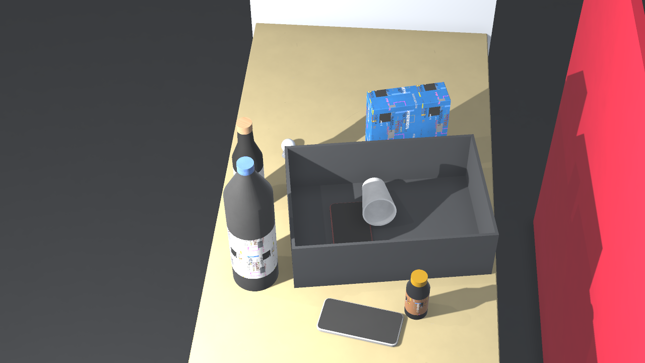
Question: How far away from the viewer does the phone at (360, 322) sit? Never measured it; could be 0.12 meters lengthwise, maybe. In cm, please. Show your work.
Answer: True size ≈ 15.0 cm
Opposite edges: (320, 313), (400, 330)
Apparent size = √((400 - 320)² + (330 - 313)²) = 82 px
Focal length ≈ 1010 px
Distance from the camera = focal length · true size / apparent size = 1010 · 15.0 / 82 = 184.8 cm
